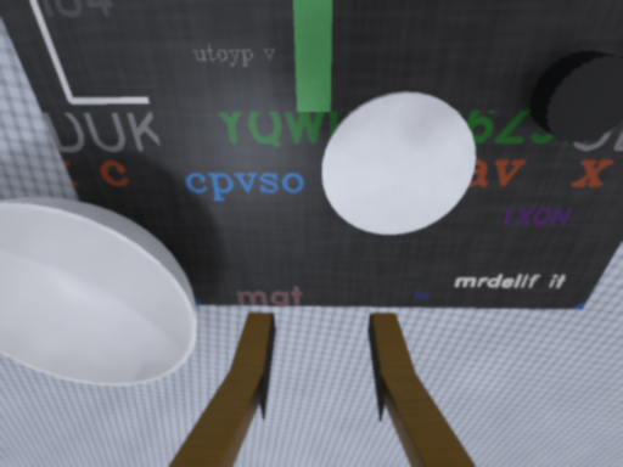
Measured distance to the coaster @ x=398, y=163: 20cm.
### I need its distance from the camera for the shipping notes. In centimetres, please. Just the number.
20

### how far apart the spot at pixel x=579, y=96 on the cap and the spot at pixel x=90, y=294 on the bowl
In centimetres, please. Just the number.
32

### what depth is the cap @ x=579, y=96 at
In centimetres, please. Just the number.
16

